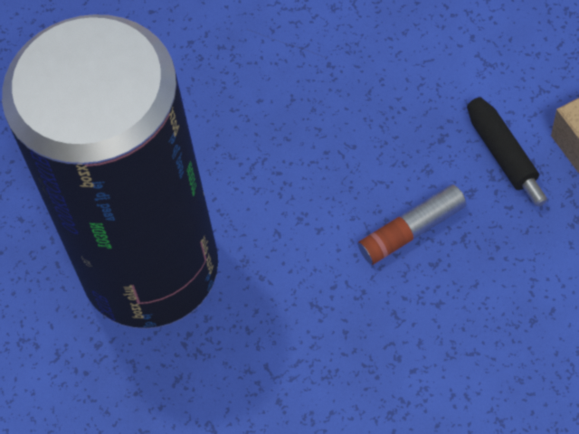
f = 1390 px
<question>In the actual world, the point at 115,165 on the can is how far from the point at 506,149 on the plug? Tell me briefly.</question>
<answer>Just about 18.5 cm.</answer>
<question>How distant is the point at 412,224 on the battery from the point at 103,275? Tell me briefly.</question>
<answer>Roughly 12.1 cm.</answer>
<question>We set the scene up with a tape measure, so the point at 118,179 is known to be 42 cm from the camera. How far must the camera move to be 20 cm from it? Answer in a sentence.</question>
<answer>That would be 22 cm.</answer>
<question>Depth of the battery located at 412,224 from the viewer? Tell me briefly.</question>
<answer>Depth: 52.7 cm.</answer>
